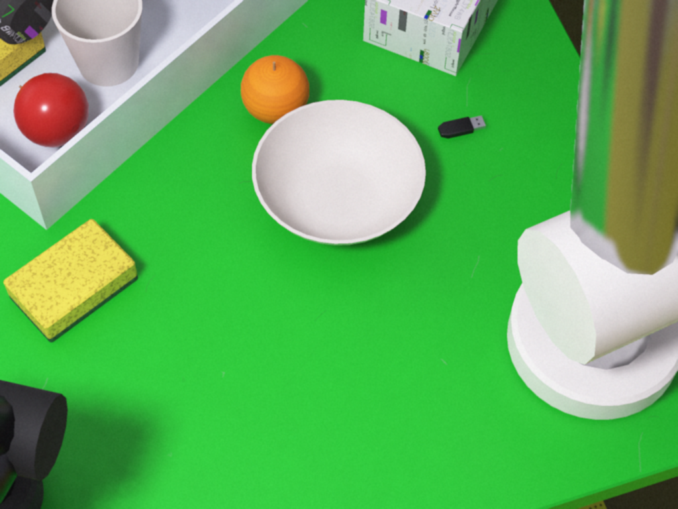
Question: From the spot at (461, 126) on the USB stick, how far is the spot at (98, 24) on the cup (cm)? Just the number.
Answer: 35.1

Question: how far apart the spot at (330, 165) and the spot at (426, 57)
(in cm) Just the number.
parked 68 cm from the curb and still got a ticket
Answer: 14.9

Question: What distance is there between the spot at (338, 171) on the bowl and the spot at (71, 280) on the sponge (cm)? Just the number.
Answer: 25.6

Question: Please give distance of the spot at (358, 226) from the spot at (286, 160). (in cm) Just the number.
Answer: 8.9

